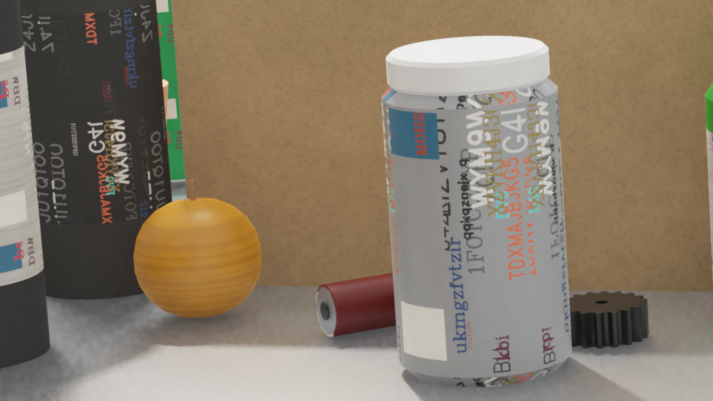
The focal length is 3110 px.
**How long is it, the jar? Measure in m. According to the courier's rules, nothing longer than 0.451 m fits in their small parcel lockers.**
0.16 metres

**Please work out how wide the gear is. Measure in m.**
0.04 metres

